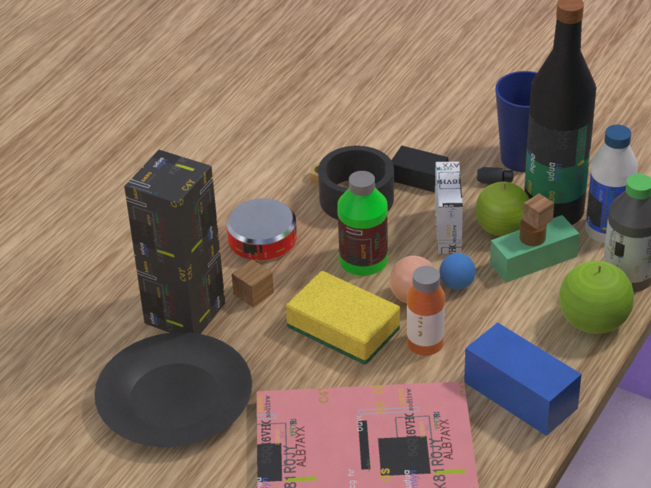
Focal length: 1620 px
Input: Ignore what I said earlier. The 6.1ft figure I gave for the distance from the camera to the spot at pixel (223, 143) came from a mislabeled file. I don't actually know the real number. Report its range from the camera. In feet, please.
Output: Measured from the camera, the spot at pixel (223, 143) is 7ft away.
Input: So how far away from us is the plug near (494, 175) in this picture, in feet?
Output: The depth of the plug near (494, 175) is 6.7ft.
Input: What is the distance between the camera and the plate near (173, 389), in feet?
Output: The plate near (173, 389) has a depth from the camera of 5.9ft.
